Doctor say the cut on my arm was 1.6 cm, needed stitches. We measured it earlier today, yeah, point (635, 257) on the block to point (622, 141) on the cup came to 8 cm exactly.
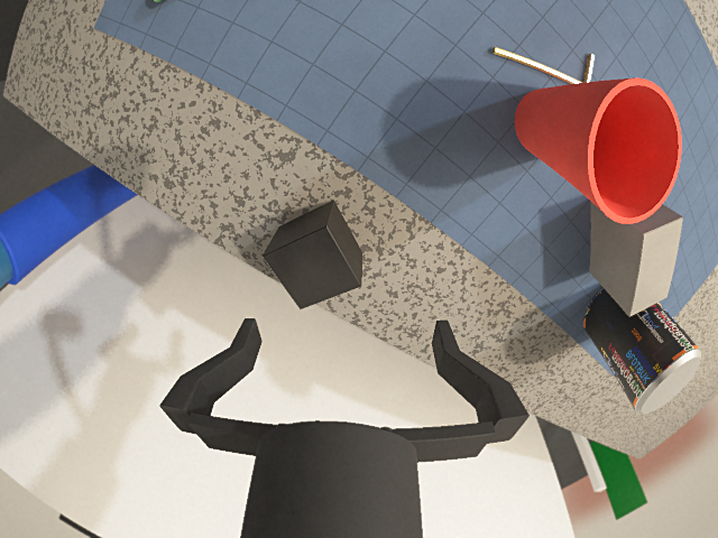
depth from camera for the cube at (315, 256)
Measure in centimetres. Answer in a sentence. The cube at (315, 256) has a depth from the camera of 17.8 centimetres.
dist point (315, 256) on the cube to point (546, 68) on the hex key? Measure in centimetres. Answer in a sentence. A straight line from point (315, 256) on the cube to point (546, 68) on the hex key would be 19.1 centimetres long.
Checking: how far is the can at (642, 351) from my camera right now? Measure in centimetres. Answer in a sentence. Seen from the camera, the can at (642, 351) lies at a depth of 17.1 centimetres.
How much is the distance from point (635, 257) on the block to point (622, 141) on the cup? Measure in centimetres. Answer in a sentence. The direct distance between point (635, 257) on the block and point (622, 141) on the cup works out to 8 centimetres.
